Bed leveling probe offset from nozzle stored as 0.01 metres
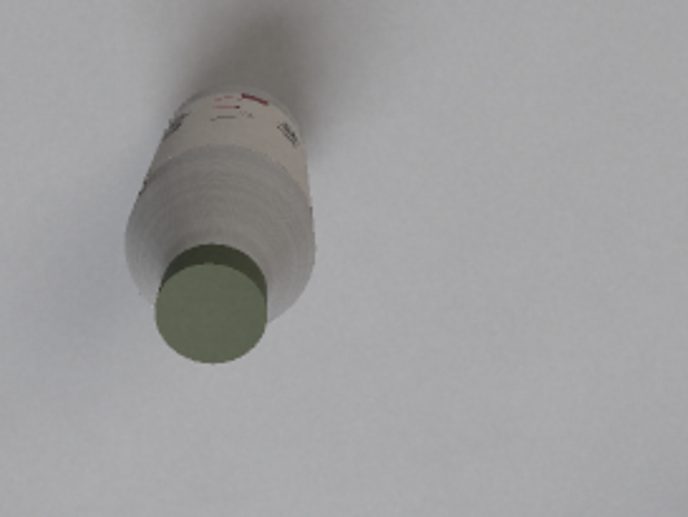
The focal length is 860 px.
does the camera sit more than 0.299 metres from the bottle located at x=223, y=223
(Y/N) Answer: N
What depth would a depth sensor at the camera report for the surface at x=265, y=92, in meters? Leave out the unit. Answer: 0.341
